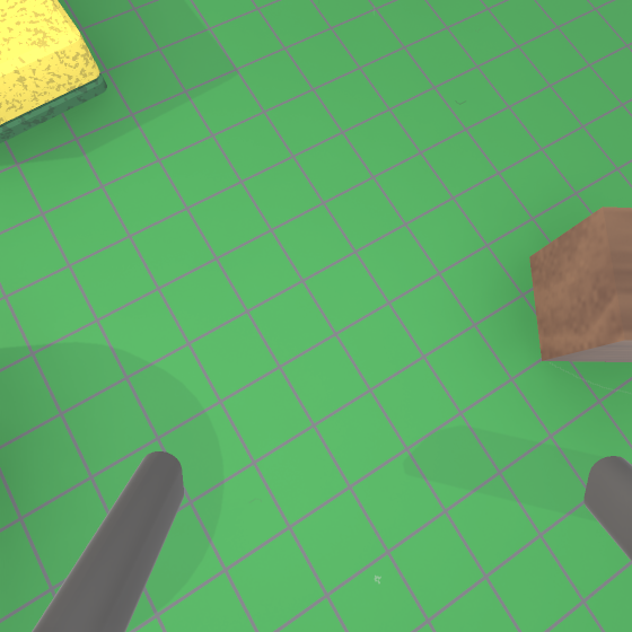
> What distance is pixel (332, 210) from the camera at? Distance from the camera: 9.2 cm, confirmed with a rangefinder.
9.2 cm.
